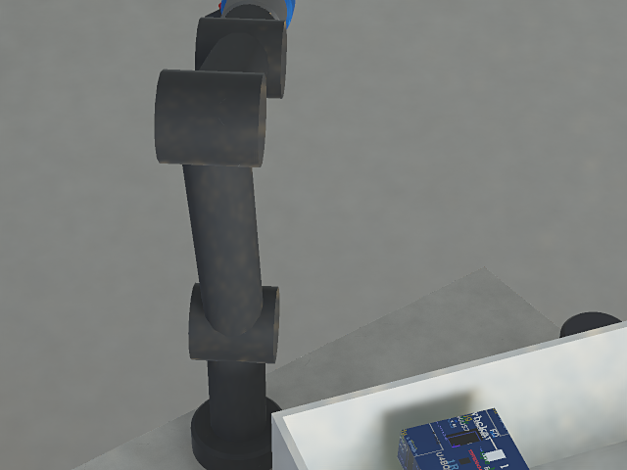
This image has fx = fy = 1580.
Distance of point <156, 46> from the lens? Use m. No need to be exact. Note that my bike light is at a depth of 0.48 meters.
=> 3.9 meters.
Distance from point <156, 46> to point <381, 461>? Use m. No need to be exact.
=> 2.5 meters.
